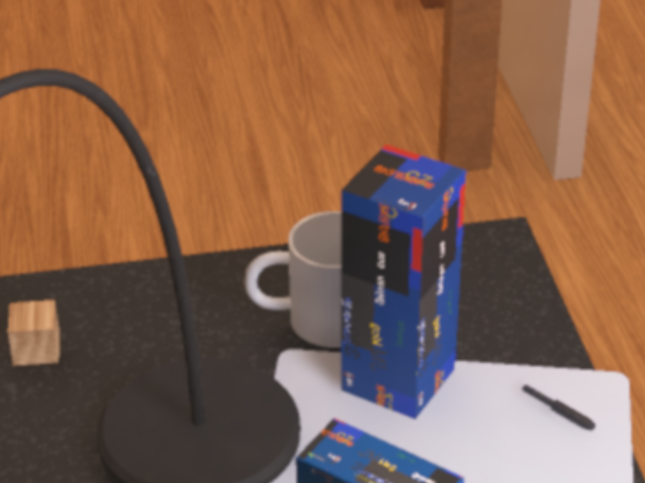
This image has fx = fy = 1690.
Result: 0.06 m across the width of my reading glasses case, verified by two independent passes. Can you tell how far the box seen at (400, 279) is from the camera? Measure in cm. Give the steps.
Real size ≈ 9.2 cm
Opposite edges: (341, 278), (459, 285)
Apparent size = √((459 - 341)² + (285 - 278)²) = 118 px
Depth = focal length · real size / apparent size = 1690 · 9.2 / 118 = 131.8 cm
